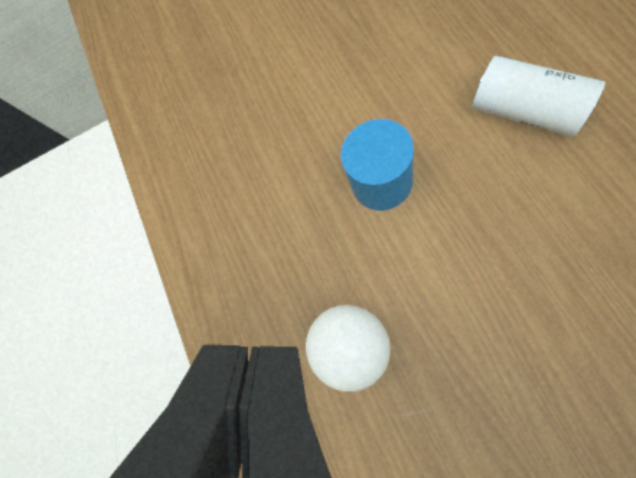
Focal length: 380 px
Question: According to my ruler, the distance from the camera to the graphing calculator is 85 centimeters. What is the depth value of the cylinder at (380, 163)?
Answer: It's roughly 18.2 centimeters from the lens.

